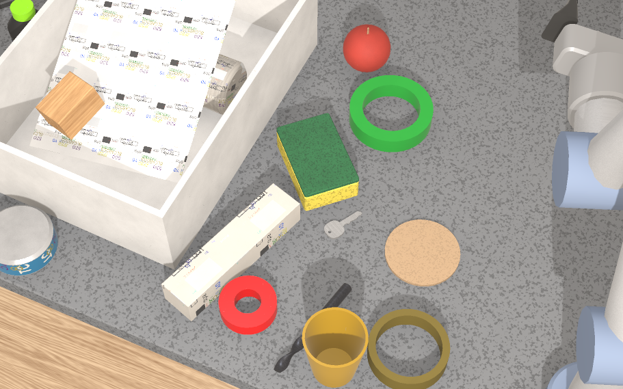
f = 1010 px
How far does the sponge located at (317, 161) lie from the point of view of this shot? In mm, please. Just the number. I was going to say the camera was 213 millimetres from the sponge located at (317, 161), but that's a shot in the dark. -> 1268
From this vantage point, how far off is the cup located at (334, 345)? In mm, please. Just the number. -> 1163
